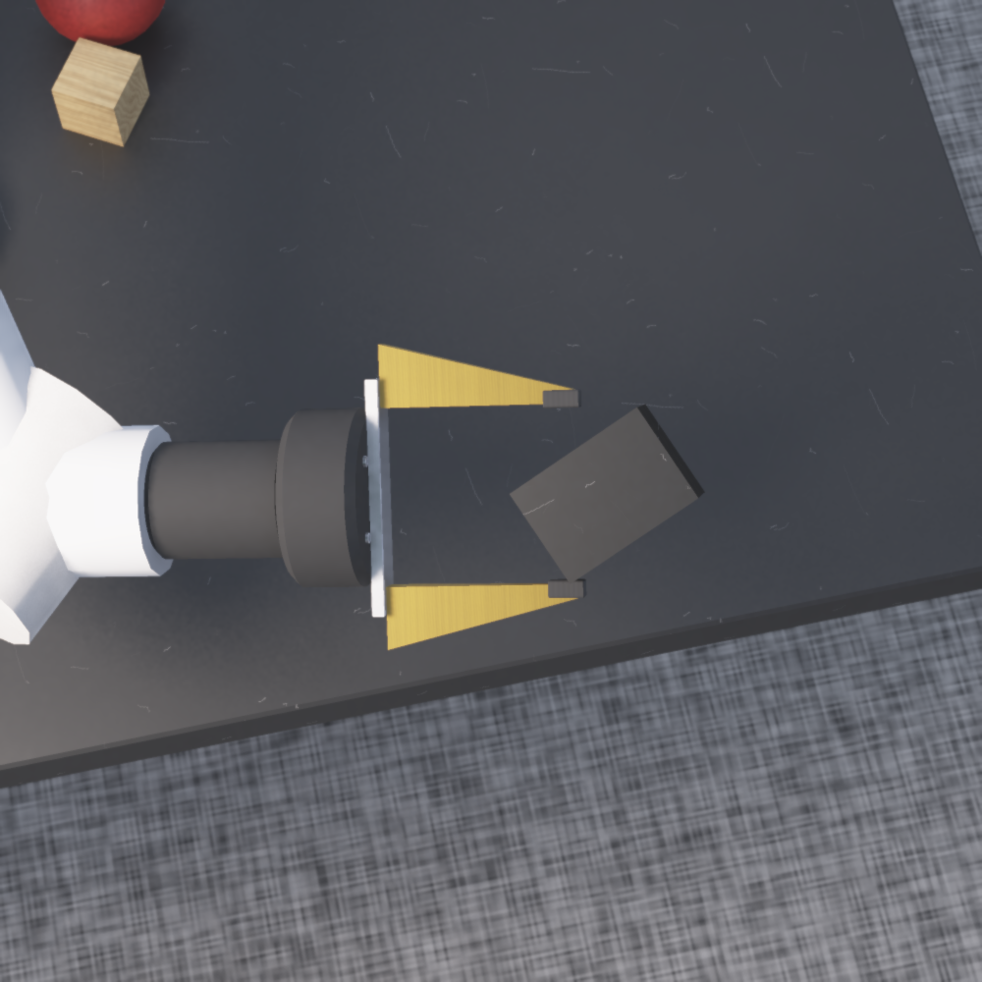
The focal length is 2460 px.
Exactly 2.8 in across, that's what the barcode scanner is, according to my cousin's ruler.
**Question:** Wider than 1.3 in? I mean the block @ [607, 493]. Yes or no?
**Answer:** yes

